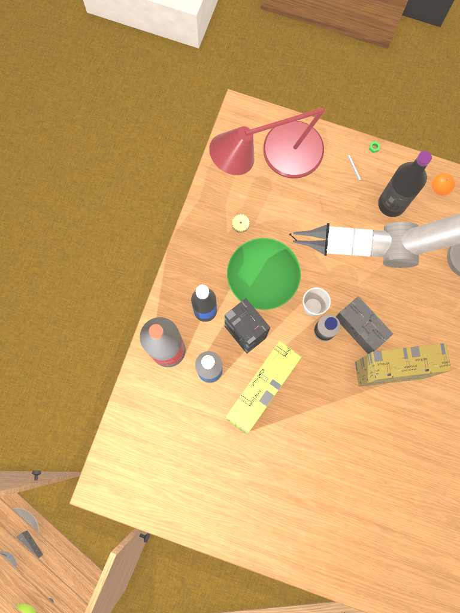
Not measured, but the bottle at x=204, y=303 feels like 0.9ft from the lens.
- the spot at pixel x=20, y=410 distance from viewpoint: 8.3ft
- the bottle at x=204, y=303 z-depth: 5.1ft
